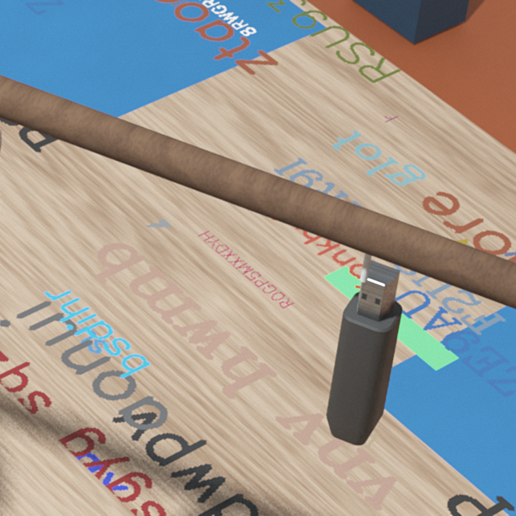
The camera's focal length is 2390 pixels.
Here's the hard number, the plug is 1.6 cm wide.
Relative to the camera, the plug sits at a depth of 67.6 cm.
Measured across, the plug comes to 1.6 cm.
